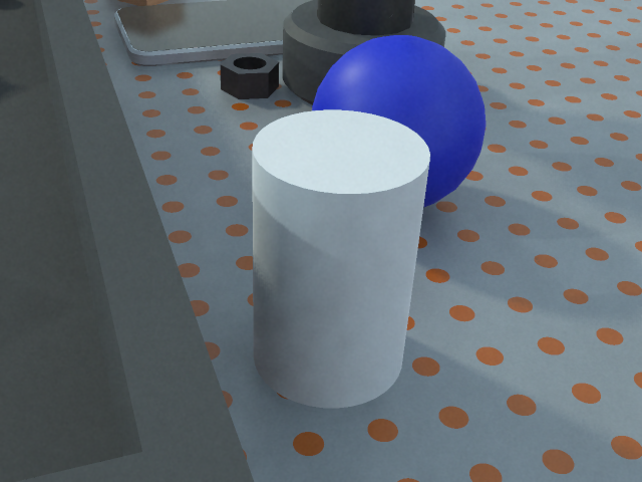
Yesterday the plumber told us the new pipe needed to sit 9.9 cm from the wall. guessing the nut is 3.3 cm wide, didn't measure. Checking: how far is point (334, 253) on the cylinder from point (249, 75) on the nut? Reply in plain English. Estimated: 21.3 cm.
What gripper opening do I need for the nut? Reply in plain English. About 2.8 cm across.
